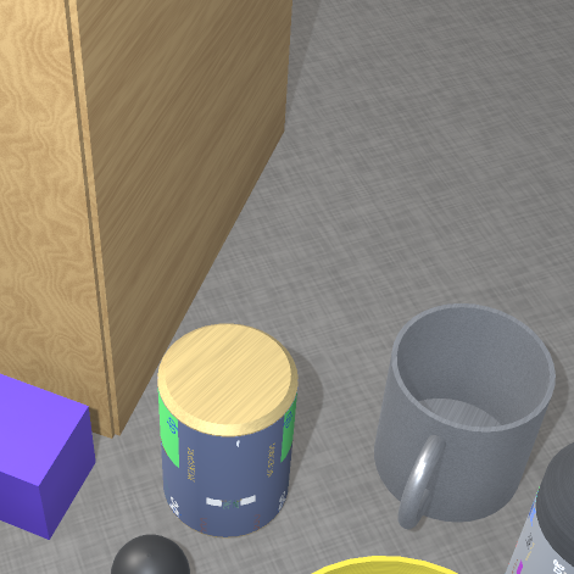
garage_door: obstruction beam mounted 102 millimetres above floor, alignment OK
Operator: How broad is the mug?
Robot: around 85 millimetres
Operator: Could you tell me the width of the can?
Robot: around 70 millimetres
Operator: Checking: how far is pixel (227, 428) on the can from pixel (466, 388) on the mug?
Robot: around 198 millimetres
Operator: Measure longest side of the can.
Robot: around 125 millimetres
